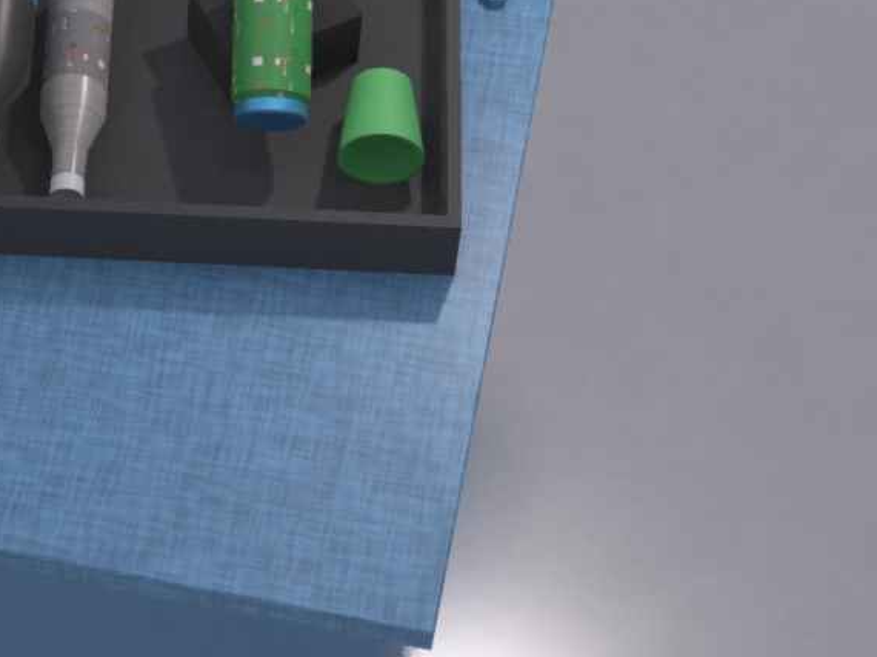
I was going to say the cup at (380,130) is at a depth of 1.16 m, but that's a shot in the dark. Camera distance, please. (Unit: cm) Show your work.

Real size ≈ 10.5 cm
Endpoints: (380, 68), (380, 183)
Size in the image = 183 − 68 = 115 px
Focal length ≈ 3640 px
Distance from the camera = focal length × real size / size in the image = 3640 × 10.5 / 115 = 332.3 cm
